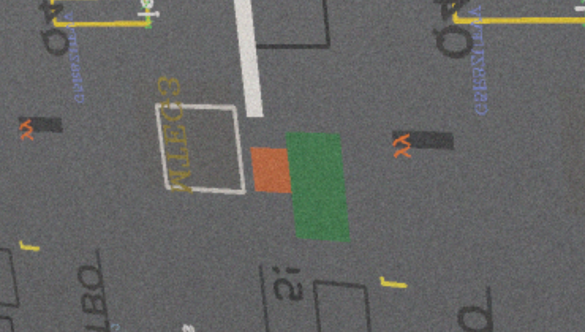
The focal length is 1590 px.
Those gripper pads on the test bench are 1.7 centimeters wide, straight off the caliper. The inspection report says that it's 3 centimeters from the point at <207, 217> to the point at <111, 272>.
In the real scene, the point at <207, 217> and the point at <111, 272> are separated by 3 centimeters, point to point.
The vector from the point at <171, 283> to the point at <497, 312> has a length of 7.2 centimeters.
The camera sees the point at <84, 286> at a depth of 33.2 centimeters.
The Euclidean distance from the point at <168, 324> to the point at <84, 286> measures 2.2 centimeters.
